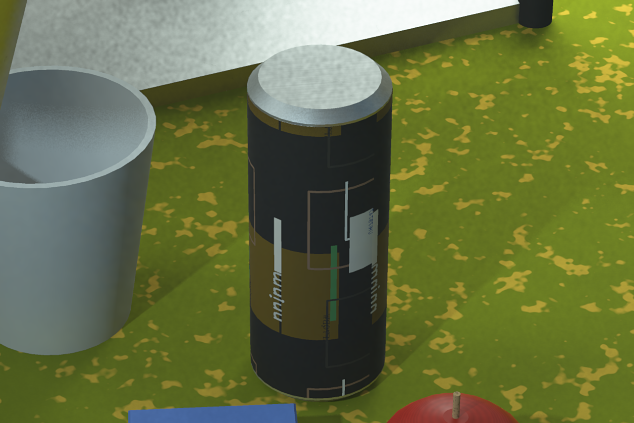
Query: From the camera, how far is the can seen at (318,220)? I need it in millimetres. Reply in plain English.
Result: The distance from the camera to the can seen at (318,220) is 871 mm.
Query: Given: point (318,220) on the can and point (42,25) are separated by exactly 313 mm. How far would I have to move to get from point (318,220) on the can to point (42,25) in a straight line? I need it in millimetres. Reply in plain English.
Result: Measured in 3D, the distance from point (318,220) on the can to point (42,25) is 313 mm.
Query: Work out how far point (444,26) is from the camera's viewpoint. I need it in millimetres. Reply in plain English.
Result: Relative to the camera, point (444,26) sits at a depth of 1148 mm.
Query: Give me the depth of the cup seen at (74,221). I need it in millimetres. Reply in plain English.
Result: Measured from the camera, the cup seen at (74,221) is 903 mm away.
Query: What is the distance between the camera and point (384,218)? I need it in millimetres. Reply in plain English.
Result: Point (384,218) sits 891 mm from the camera.
